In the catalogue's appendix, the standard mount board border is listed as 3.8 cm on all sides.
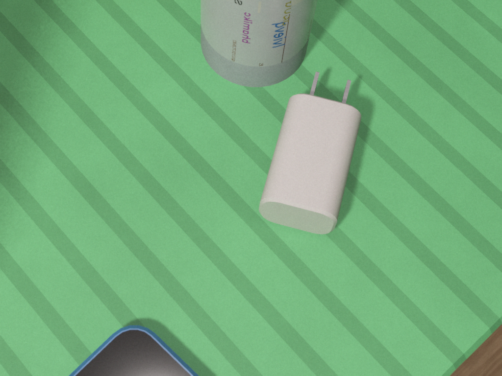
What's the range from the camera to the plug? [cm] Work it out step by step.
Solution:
True size ≈ 5.0 cm
Opposite edges: (294, 228), (328, 99)
Apparent size = √((328 − 294)² + (228 − 99)²) = 133 px
Focal length ≈ 830 px
Distance from the camera = focal length × true size / apparent size = 830 × 5.0 / 133 = 31.2 cm
